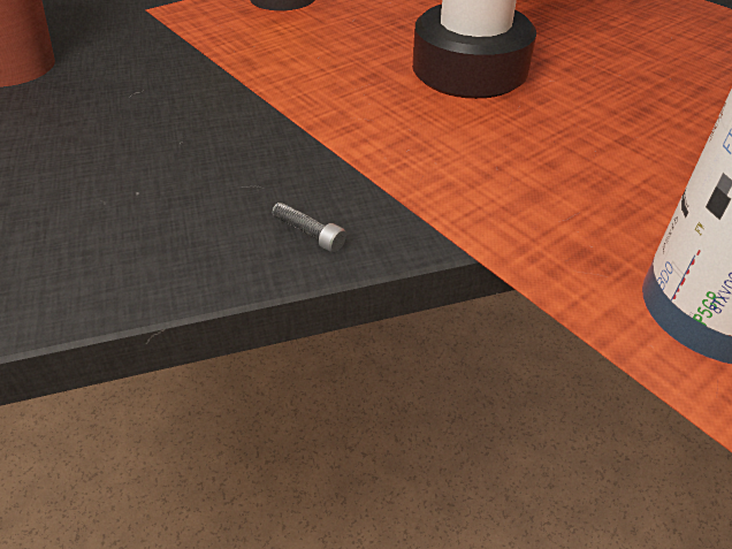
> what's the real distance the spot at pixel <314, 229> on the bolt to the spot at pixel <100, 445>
Roughly 948 millimetres
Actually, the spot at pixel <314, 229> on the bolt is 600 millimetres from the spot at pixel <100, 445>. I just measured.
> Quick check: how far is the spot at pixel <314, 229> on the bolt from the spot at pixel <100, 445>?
600 millimetres
